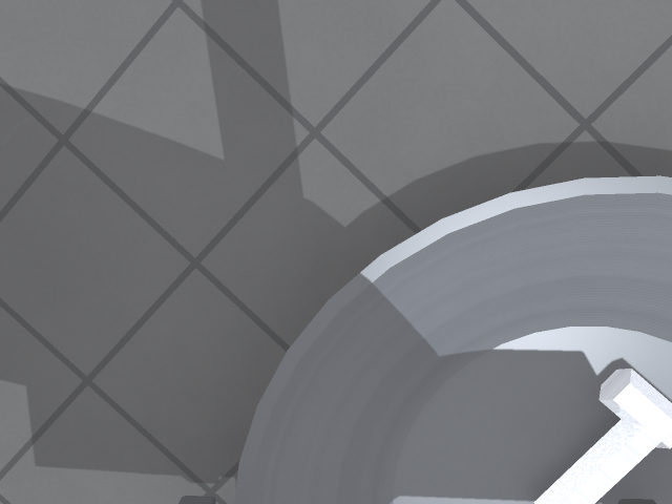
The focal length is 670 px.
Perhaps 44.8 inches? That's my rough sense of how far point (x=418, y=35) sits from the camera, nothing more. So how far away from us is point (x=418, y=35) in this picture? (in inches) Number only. 5.5
